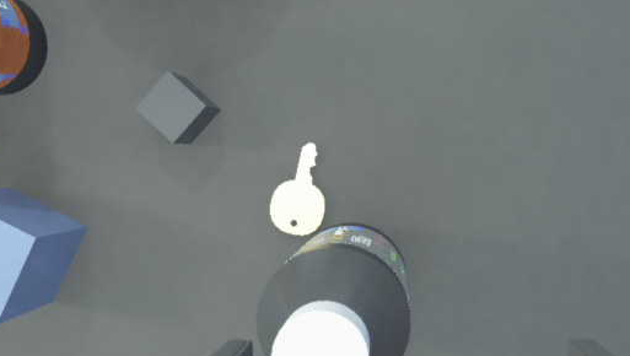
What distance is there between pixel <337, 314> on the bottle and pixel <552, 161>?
I'd say 167 mm.
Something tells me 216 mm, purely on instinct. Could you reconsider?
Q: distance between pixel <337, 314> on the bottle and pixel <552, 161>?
I get 167 mm.
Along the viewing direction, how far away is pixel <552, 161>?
Depth: 292 mm.
